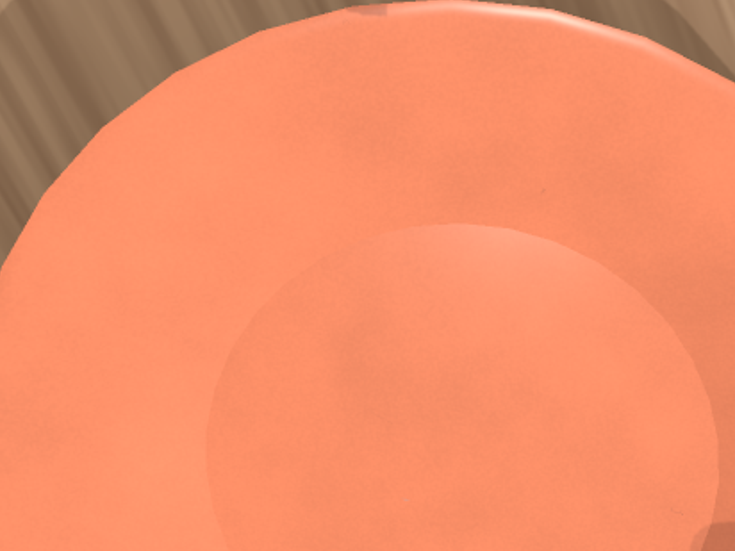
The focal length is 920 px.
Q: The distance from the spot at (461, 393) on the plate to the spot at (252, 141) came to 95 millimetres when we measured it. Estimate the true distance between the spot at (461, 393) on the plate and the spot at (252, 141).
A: 95 millimetres, going by the figure you gave.
